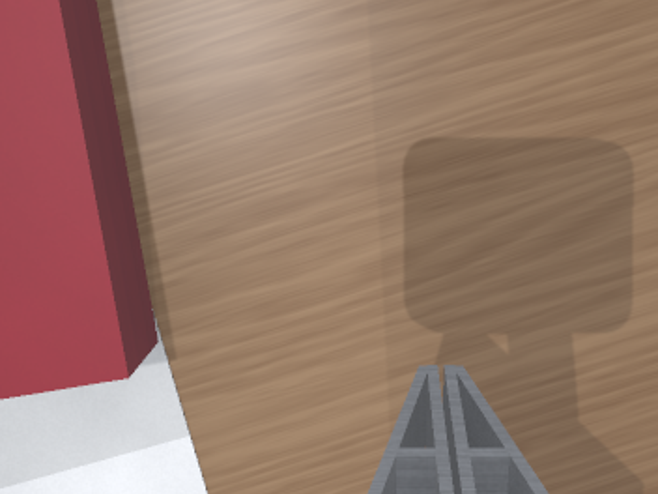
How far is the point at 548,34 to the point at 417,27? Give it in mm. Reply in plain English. A string stretched from the point at 548,34 to the point at 417,27 would measure 33 mm.
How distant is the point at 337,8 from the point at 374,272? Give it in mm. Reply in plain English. Taking depth into account, the point at 374,272 and the point at 337,8 are 66 mm apart.
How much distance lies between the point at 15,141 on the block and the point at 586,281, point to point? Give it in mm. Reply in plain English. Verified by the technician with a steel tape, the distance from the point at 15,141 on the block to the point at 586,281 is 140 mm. The point at 15,141 on the block and the point at 586,281 are 140 mm apart.
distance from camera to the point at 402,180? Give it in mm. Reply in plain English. The depth of the point at 402,180 is 232 mm.
